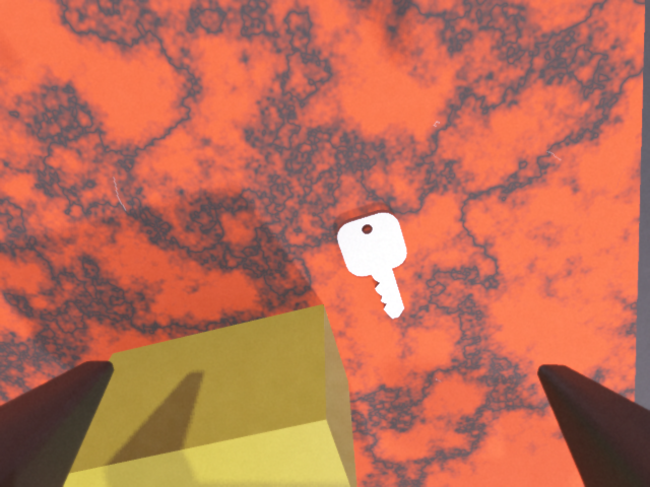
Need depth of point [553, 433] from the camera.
21 cm
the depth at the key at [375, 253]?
17 cm
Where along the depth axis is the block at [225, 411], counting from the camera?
14 cm
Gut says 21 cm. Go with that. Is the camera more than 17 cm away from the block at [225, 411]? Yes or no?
no
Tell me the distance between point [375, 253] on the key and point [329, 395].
5 cm
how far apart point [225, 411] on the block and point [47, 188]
10 cm
